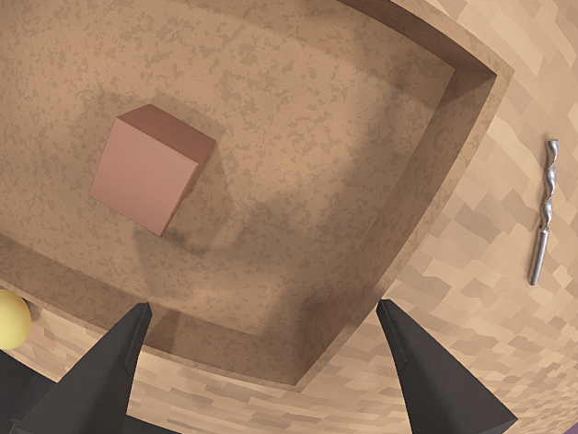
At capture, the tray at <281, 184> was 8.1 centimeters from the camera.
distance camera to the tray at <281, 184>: 8.1 centimeters
